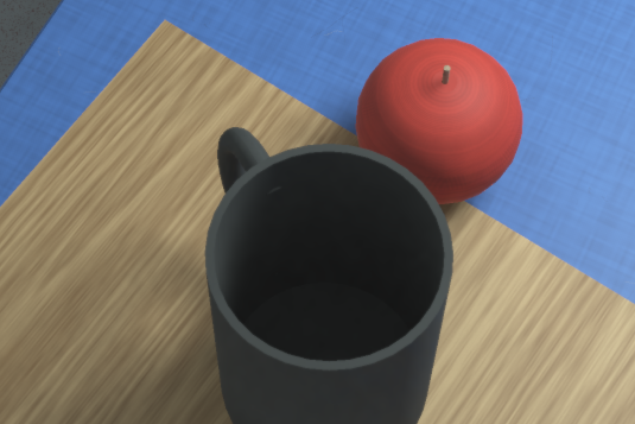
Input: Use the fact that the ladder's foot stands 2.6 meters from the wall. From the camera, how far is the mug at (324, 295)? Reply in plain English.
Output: The range from the camera to the mug at (324, 295) is 0.634 meters.
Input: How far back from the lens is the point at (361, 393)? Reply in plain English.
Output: In camera coordinates, the point at (361, 393) has a depth of 0.527 meters.
